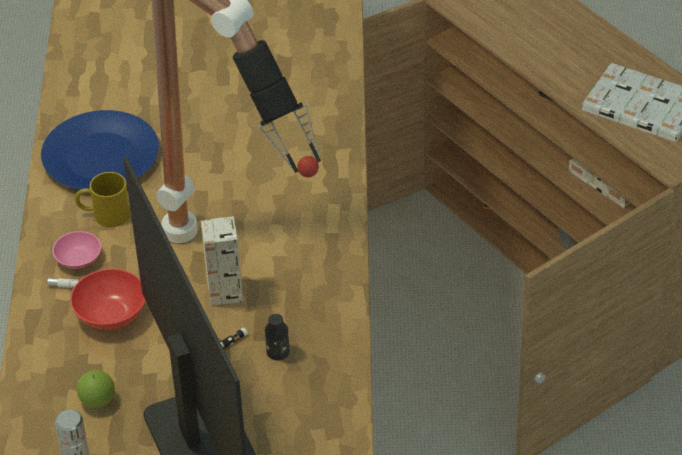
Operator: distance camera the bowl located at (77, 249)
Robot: 4.41 m
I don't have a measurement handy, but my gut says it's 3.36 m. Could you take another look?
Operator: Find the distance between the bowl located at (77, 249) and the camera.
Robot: 4.41 m
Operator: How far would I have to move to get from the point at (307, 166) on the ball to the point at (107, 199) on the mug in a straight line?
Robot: 0.57 m
